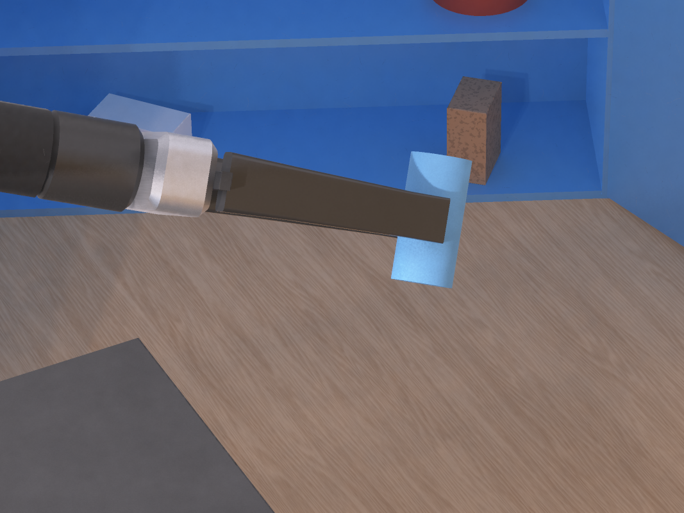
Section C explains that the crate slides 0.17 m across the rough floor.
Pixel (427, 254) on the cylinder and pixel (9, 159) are 0.22 m apart.
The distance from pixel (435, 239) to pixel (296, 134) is 1.82 m.
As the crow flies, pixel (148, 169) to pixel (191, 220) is 1.76 m.
